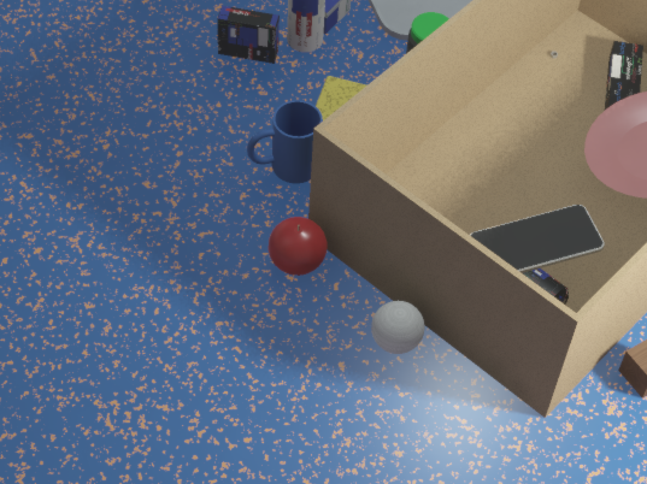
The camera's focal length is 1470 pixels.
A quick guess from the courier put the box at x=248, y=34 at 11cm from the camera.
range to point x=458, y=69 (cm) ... 201
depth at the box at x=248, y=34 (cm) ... 210
